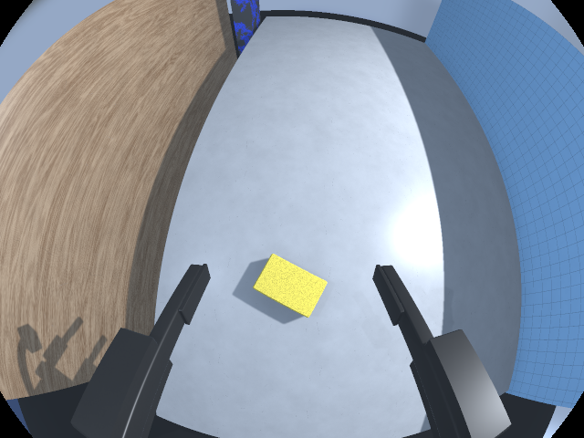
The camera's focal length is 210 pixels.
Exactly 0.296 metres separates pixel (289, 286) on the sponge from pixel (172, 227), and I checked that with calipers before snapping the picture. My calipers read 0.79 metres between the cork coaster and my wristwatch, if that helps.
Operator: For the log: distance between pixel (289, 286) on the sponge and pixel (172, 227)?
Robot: 0.296 metres
